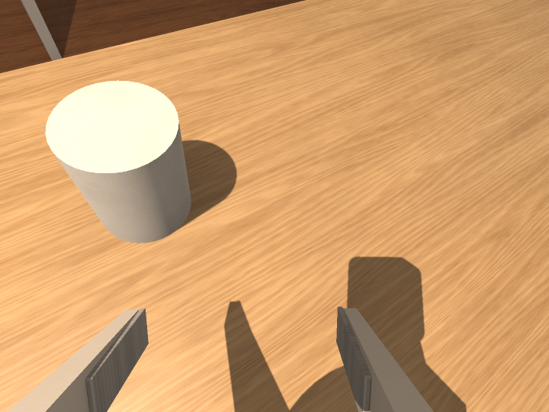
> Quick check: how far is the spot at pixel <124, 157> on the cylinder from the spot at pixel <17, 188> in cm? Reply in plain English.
Going straight from the spot at pixel <124, 157> on the cylinder to the spot at pixel <17, 188> covers 11.6 centimeters.
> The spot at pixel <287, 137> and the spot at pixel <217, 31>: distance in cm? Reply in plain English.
The distance from the spot at pixel <287, 137> to the spot at pixel <217, 31> is 14 centimeters.
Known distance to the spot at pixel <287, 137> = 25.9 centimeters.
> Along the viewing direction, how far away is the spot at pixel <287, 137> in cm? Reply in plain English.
The spot at pixel <287, 137> has a depth from the camera of 25.9 centimeters.
